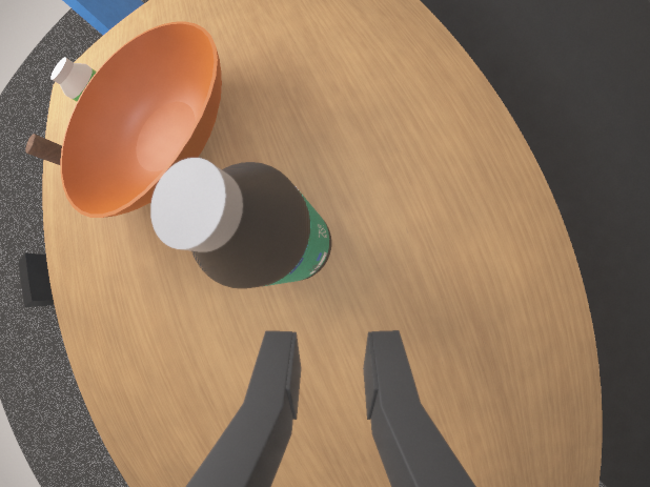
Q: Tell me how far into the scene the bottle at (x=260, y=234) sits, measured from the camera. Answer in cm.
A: 10.6
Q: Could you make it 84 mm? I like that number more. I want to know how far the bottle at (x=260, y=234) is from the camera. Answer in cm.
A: 10.6
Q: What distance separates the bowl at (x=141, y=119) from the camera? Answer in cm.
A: 26
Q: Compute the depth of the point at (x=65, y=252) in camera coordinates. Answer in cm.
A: 27.1
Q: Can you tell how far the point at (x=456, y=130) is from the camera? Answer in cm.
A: 21.7
